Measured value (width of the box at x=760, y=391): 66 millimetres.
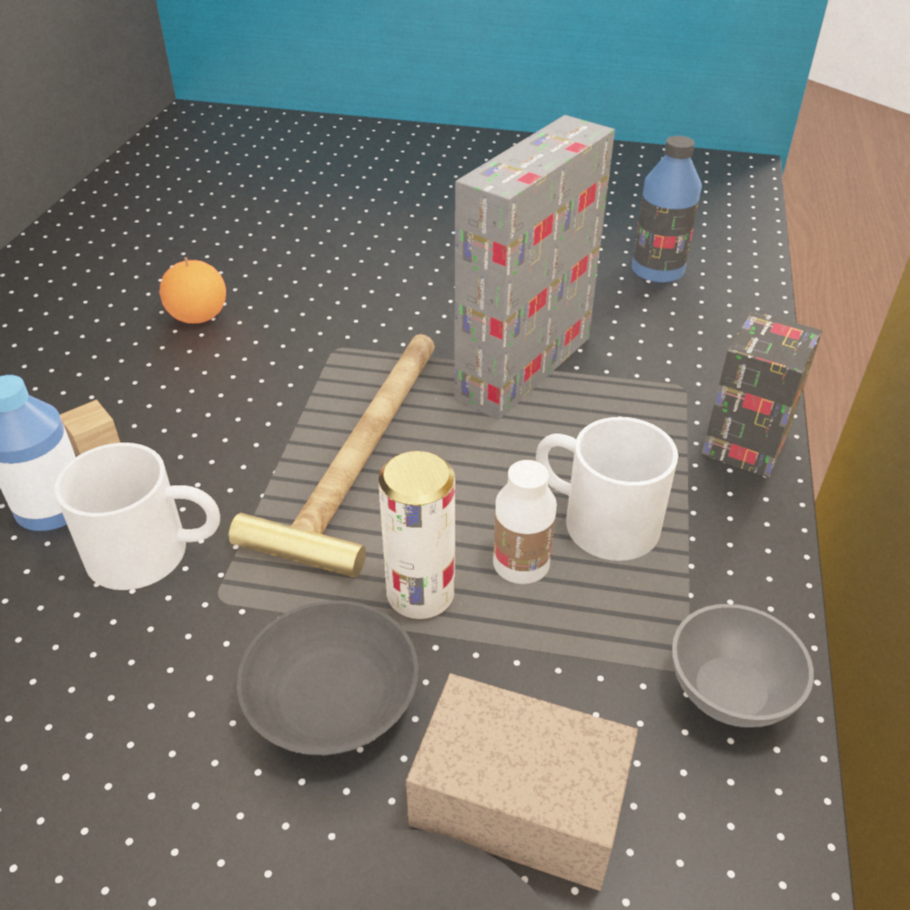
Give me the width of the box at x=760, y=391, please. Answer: 66 millimetres
